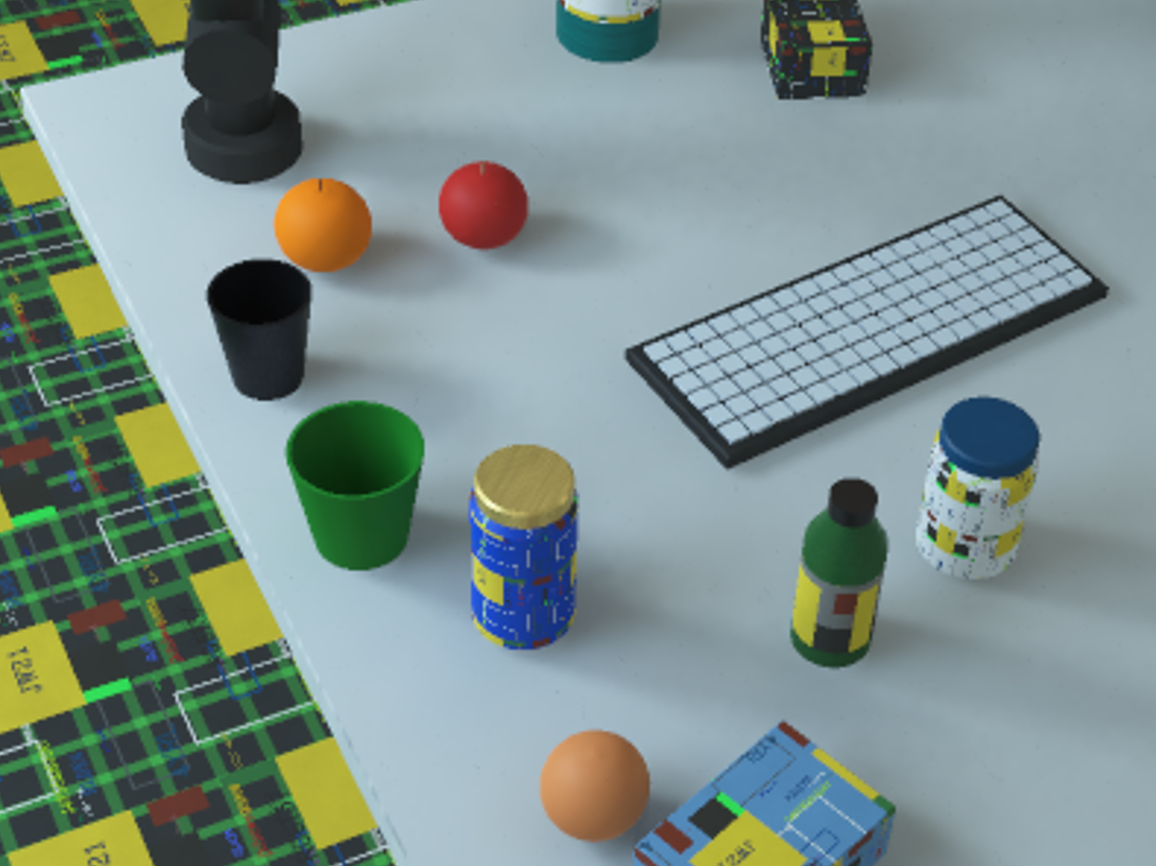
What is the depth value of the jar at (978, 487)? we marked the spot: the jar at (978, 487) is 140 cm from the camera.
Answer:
140 cm.
